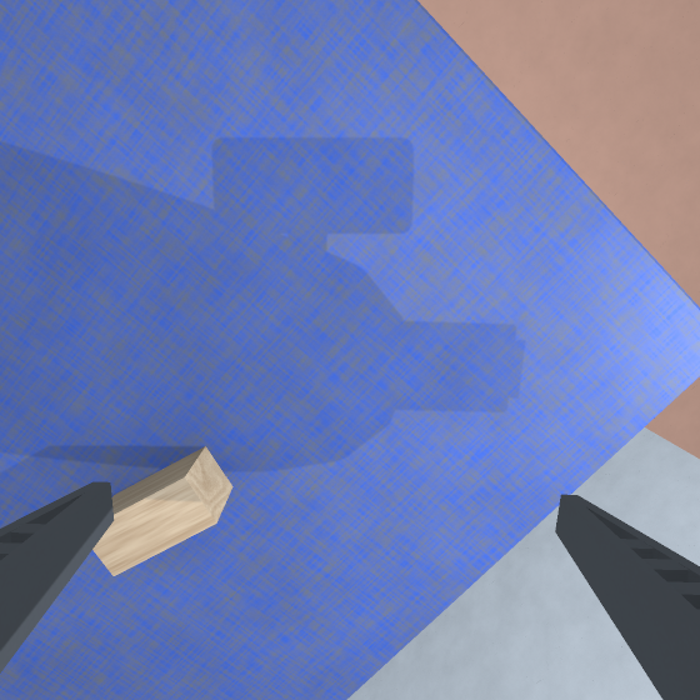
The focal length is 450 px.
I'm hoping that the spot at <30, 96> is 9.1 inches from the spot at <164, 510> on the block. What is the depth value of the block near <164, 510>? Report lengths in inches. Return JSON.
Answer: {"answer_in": 8.7}
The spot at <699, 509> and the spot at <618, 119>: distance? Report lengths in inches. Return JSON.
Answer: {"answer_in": 36}
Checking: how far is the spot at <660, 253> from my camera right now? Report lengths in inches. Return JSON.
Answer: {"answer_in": 44.2}
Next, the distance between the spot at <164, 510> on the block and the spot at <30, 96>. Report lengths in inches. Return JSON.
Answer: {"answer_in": 8.1}
